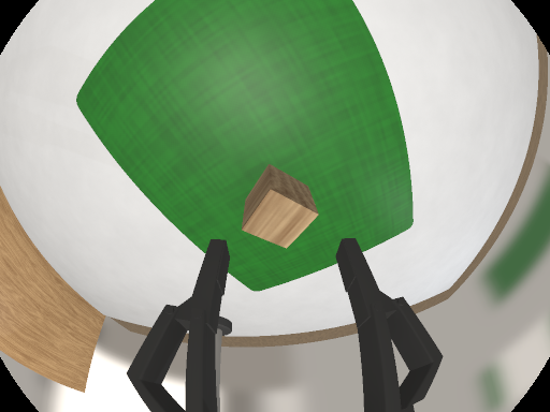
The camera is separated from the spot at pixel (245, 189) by 17 centimeters.
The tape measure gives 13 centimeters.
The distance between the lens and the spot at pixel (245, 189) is 13 centimeters.
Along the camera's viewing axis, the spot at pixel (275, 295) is 22 centimeters out.
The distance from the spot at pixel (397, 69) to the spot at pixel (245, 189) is 13 centimeters.
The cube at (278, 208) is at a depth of 10 centimeters.
